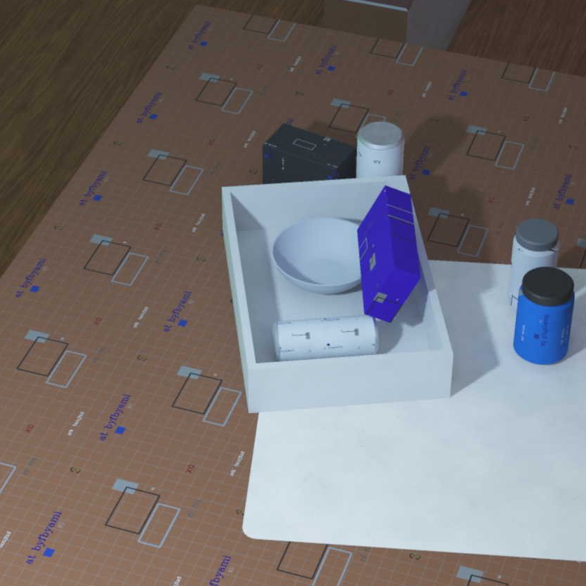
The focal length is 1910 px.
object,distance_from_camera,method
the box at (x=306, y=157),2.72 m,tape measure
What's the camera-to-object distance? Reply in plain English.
You said it's 2.72 m.

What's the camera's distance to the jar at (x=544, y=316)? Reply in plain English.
It's 2.44 m away.

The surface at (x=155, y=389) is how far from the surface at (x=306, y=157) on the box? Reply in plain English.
I get 0.46 m.

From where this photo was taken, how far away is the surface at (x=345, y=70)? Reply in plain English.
It's 3.03 m away.

